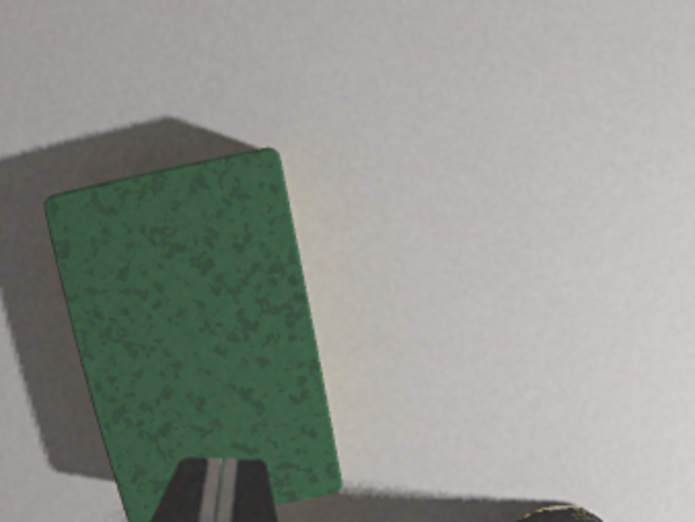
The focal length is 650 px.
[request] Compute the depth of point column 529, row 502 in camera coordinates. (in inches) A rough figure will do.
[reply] 9 inches
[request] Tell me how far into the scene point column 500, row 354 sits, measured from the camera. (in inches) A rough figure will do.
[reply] 9 inches
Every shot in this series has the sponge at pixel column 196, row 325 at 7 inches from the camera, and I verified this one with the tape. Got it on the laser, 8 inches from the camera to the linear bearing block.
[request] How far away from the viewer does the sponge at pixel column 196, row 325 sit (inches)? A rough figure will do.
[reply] 7 inches
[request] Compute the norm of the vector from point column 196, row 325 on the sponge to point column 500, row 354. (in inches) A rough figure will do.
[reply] 4 inches
